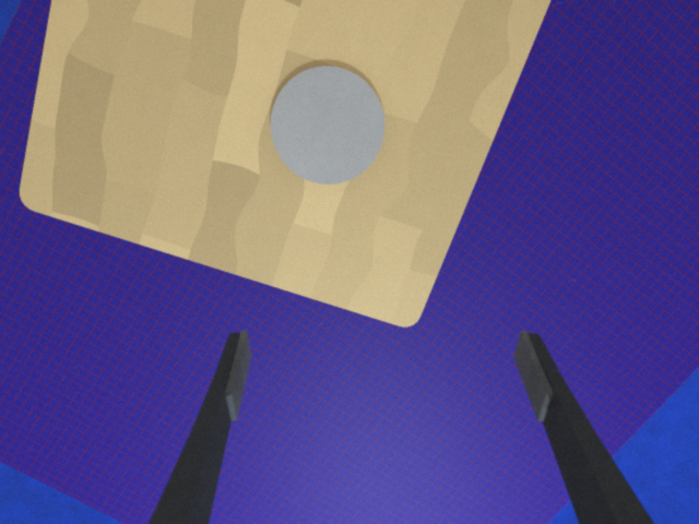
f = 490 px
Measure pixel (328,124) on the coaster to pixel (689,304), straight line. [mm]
around 356 mm

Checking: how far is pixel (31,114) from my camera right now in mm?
around 375 mm

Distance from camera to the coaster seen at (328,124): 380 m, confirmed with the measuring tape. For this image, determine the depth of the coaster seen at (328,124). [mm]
I think there's been a mix-up: it looks like 380 mm, not 380 m.

